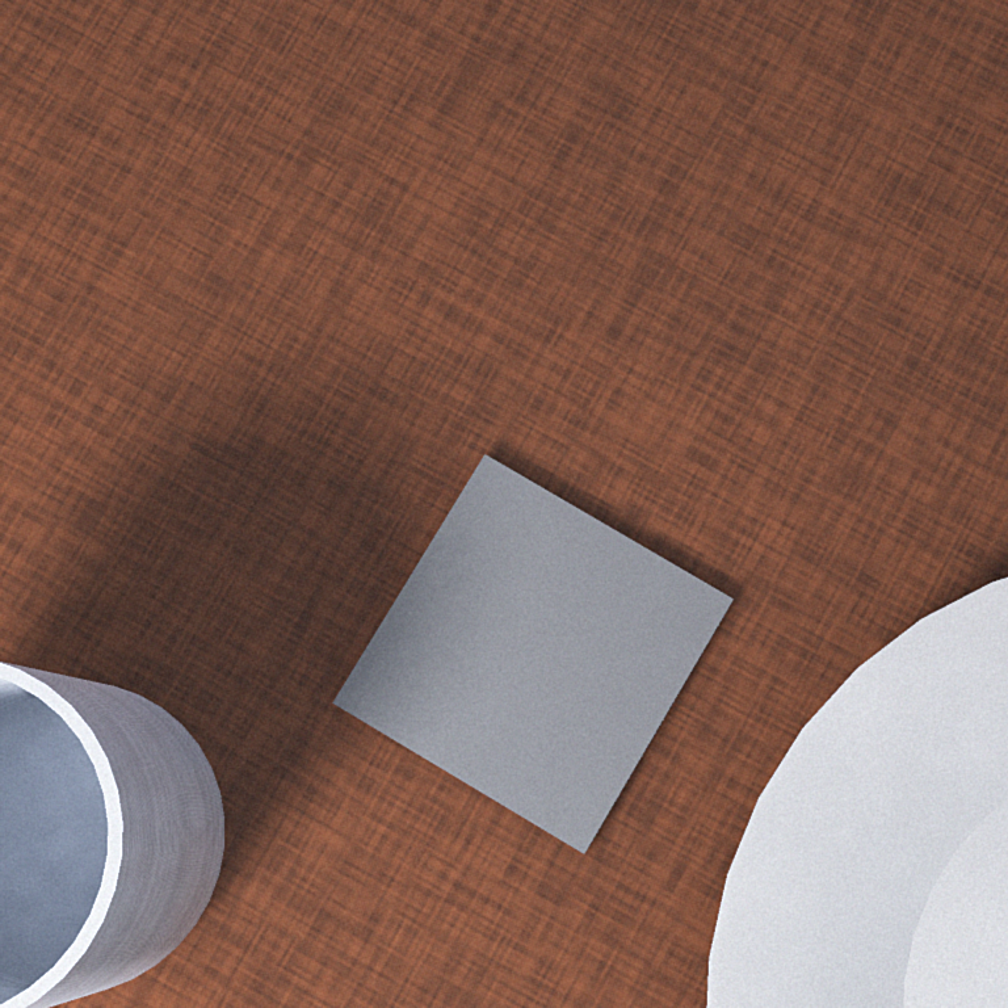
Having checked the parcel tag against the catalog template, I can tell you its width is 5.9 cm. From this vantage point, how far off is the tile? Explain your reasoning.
Actual span ≈ 7.4 cm
Edges: (409, 577), (658, 726)
Span in pixels = √((658 − 409)² + (726 − 577)²) = 290 px
Focal length ≈ 1930 px
Depth = focal length × actual span / span in pixels = 1930 × 7.4 / 290 = 49.2 cm
